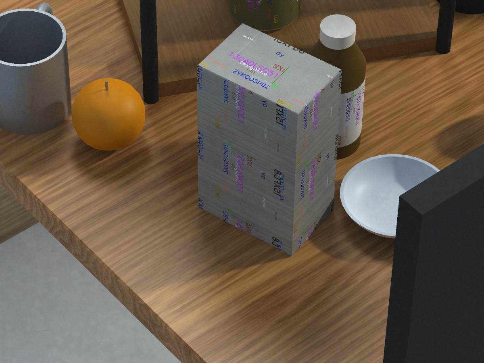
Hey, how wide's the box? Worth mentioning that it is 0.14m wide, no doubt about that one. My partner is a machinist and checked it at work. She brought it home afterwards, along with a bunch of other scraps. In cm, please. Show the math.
Actual size = 14.0 cm, as given
There's nothing to calculate: the width is 14.0 cm.
